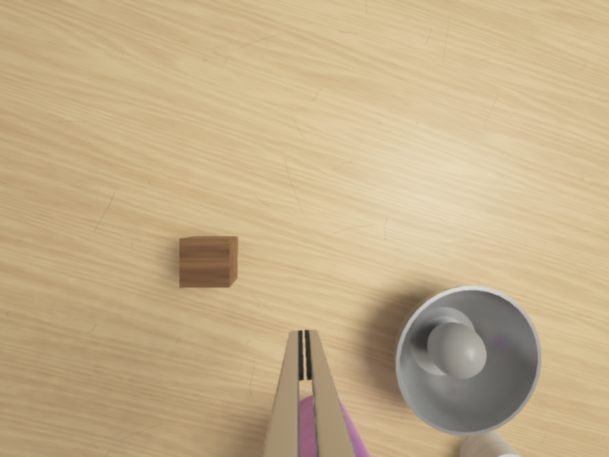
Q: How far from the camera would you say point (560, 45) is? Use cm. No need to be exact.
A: 27 cm.
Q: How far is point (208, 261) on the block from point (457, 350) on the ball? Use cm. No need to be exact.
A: 20 cm.
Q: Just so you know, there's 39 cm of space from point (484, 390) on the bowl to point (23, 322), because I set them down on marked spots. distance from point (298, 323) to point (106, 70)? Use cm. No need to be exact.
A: 27 cm.
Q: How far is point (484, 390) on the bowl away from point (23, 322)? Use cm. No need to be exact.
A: 39 cm.
